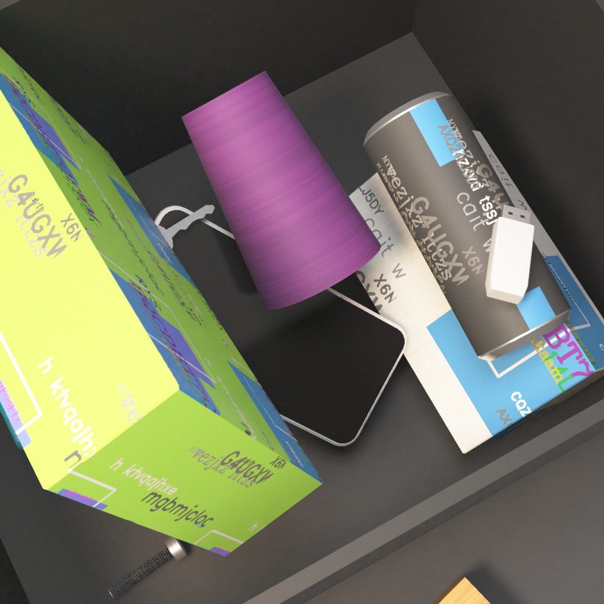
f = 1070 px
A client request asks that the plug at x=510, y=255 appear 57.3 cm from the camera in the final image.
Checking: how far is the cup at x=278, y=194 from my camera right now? around 51.6 cm
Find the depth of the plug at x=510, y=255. around 51 cm
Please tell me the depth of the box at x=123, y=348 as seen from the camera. around 35.8 cm
